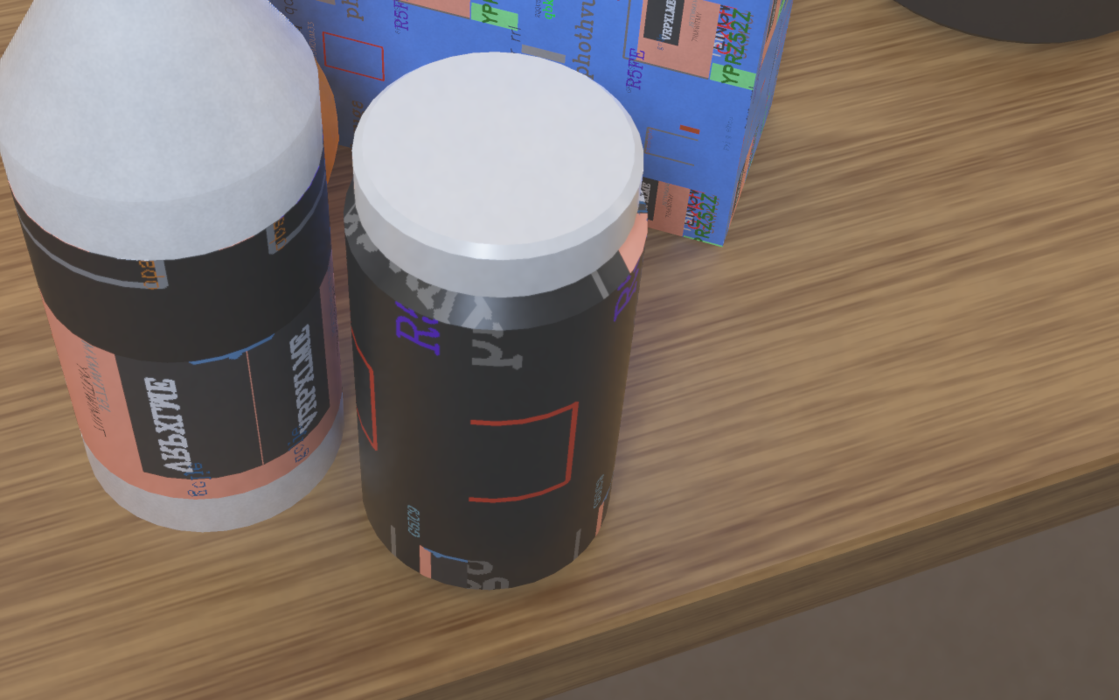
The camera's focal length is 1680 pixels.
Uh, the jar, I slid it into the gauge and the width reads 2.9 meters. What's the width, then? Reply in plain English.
About 0.061 meters, going by the photo. Is 2.9 meters a typo?
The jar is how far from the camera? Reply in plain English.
Roughly 0.331 meters.
